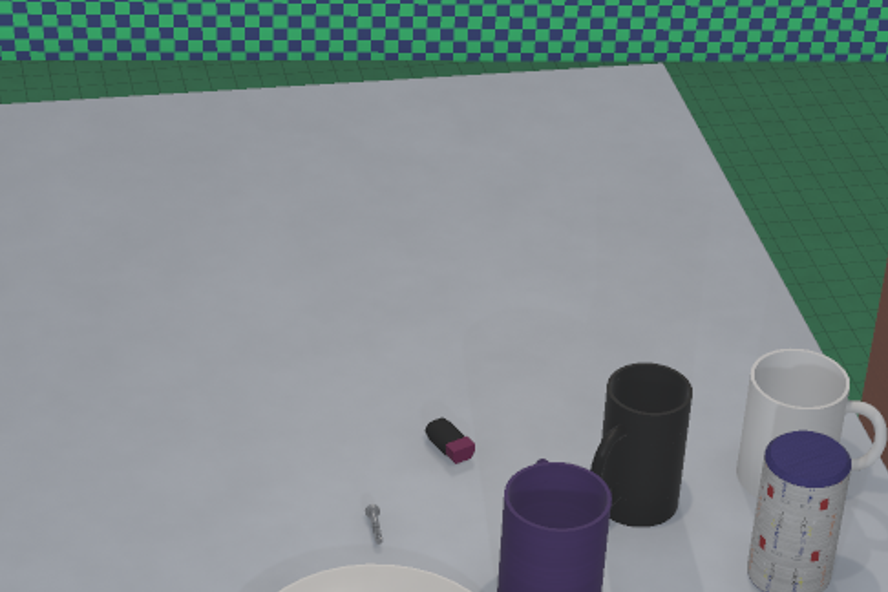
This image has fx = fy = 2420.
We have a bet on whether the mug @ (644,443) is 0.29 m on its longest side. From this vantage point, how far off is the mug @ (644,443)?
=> 1.86 m
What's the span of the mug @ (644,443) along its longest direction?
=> 0.13 m
